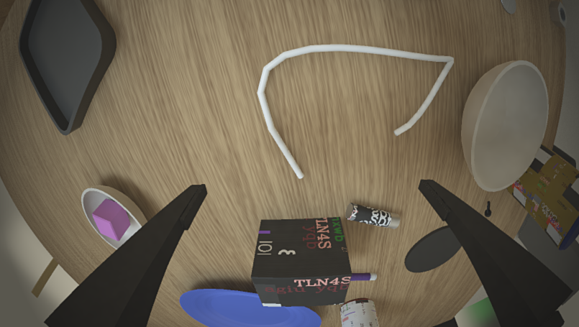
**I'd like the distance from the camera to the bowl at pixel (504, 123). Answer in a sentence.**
The distance between the lens and the bowl at pixel (504, 123) is 128 mm.

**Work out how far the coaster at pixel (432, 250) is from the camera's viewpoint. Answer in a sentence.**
Seen from the camera, the coaster at pixel (432, 250) lies at a depth of 209 mm.

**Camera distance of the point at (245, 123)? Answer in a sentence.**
Measured from the camera, the point at (245, 123) is 148 mm away.

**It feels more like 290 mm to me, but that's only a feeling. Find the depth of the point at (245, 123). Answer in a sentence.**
The distance between the lens and the point at (245, 123) is 148 mm.

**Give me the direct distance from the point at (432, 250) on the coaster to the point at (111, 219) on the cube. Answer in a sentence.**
The vector from the point at (432, 250) on the coaster to the point at (111, 219) on the cube has a length of 357 mm.

